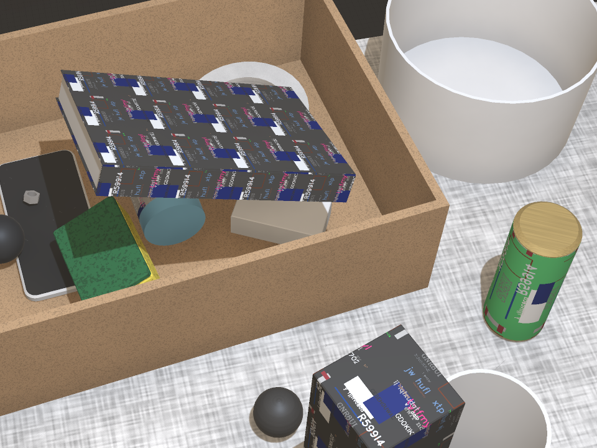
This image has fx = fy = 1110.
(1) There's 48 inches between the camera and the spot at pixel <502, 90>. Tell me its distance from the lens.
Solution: 48 inches
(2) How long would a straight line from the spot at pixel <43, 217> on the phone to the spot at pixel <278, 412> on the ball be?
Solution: ~12.5 inches
